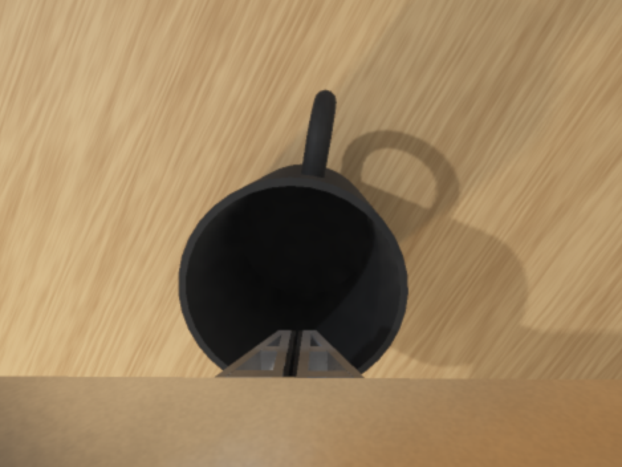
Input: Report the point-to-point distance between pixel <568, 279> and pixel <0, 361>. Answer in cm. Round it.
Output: 40cm
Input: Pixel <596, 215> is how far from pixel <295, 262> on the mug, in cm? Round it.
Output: 20cm
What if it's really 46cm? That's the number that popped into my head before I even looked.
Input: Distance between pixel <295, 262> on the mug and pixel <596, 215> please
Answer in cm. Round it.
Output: 20cm
